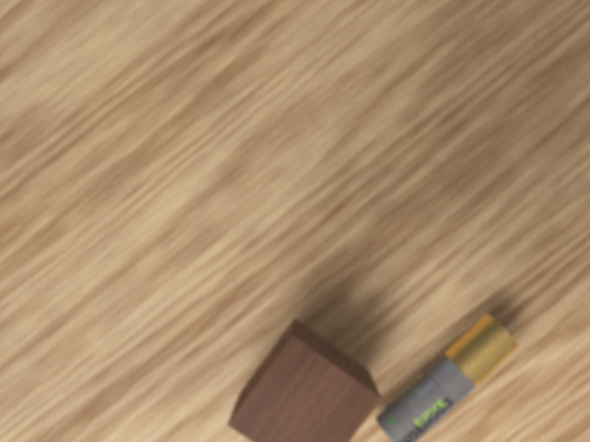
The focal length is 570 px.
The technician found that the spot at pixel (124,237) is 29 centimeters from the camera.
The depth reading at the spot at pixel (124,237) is 29 centimeters.
